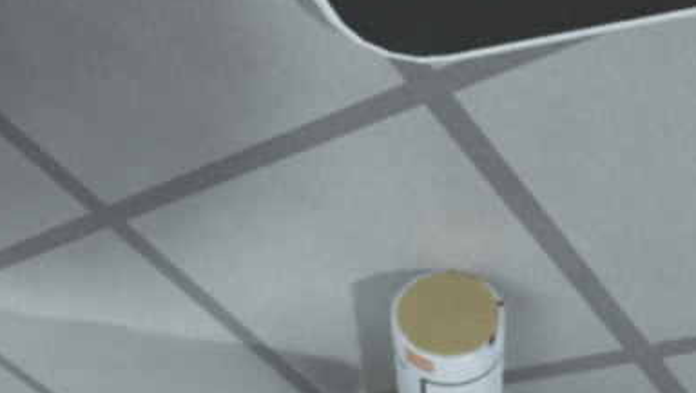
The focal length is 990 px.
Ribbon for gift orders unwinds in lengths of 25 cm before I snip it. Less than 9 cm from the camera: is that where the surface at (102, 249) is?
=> no
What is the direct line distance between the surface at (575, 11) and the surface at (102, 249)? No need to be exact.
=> 8 cm
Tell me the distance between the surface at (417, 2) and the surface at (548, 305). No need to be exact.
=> 6 cm
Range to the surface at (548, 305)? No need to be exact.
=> 13 cm
